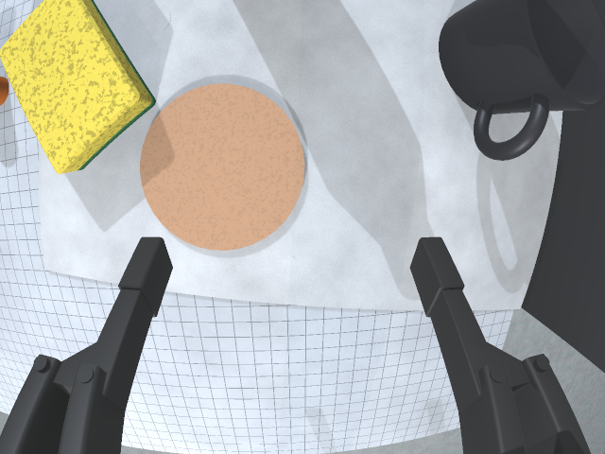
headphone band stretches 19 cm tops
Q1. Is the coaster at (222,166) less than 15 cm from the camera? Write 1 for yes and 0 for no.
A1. 0

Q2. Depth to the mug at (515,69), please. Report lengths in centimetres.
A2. 12 cm

